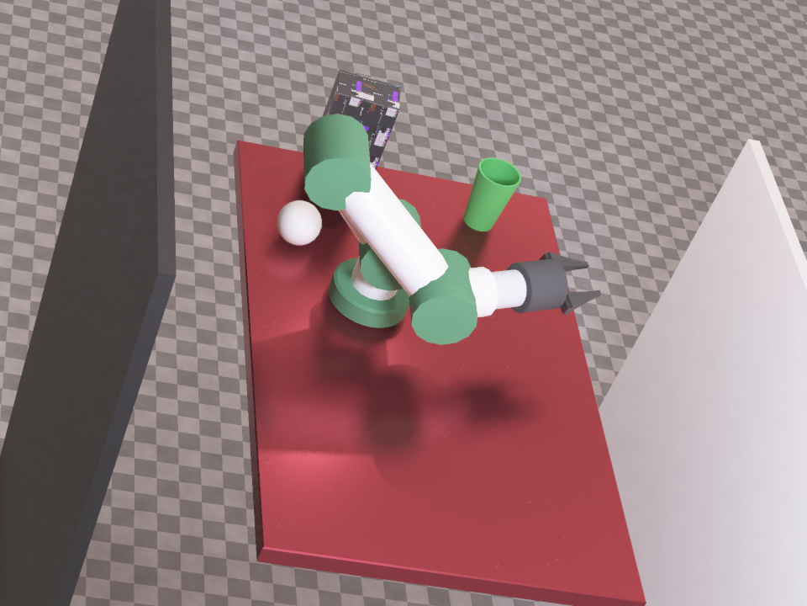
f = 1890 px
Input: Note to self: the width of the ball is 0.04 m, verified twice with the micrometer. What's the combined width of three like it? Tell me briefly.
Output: That comes to 0.12 m.
